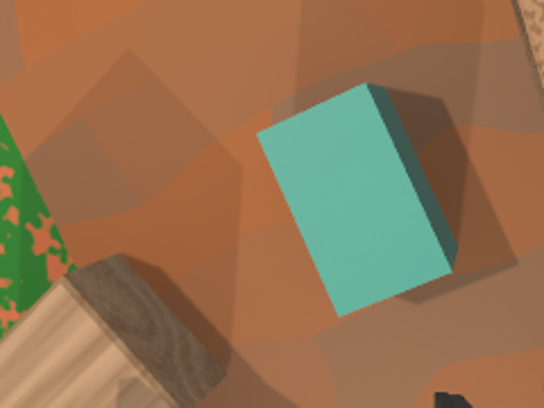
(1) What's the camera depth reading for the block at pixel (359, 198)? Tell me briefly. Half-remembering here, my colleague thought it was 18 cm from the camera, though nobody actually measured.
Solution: Approximately 19 cm.
